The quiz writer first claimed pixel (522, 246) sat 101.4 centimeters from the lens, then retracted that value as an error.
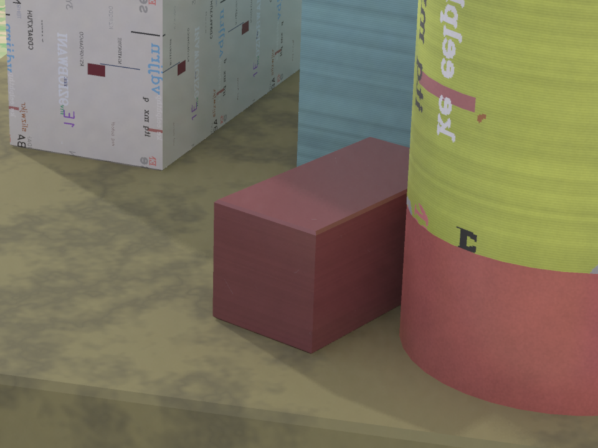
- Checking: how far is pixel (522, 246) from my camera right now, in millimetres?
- About 426 mm.
